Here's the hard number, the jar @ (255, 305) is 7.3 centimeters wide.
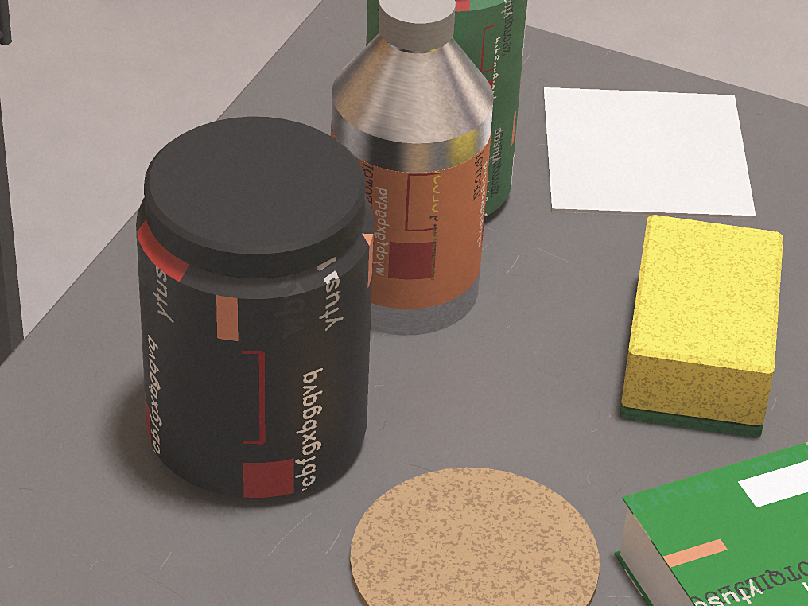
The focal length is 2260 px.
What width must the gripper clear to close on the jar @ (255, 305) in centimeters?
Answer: 7.3 centimeters.
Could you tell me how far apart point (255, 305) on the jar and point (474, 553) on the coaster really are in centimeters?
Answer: 11.4 centimeters.
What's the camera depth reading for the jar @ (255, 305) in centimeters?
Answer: 69.3 centimeters.
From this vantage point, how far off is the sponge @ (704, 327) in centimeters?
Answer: 78.8 centimeters.
